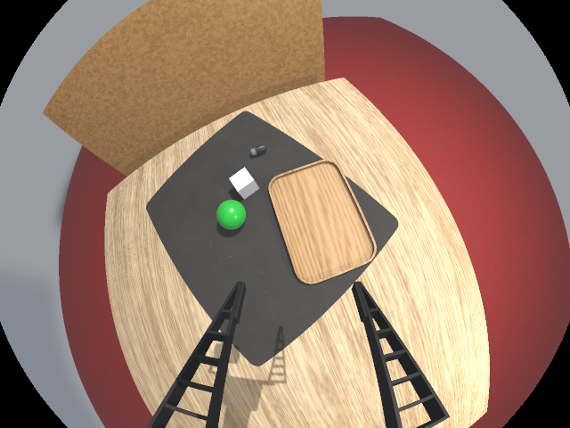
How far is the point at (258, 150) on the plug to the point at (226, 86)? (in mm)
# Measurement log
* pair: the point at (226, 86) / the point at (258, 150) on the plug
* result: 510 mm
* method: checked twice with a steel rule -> 510 mm
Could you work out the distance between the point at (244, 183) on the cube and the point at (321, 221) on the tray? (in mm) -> 233 mm
